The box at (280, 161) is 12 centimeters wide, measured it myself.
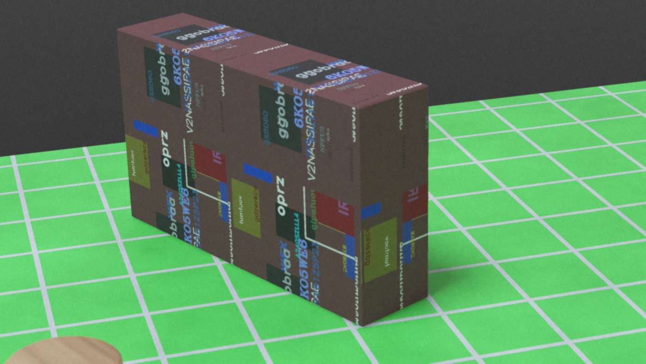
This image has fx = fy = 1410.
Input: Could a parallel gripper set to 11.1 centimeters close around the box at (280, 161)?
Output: No.
